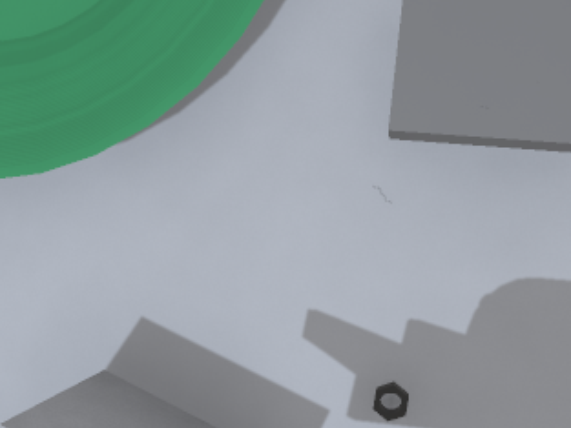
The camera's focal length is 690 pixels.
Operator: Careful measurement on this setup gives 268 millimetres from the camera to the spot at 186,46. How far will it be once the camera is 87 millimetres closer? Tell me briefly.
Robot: Going by the figure you gave, it's 181 millimetres.
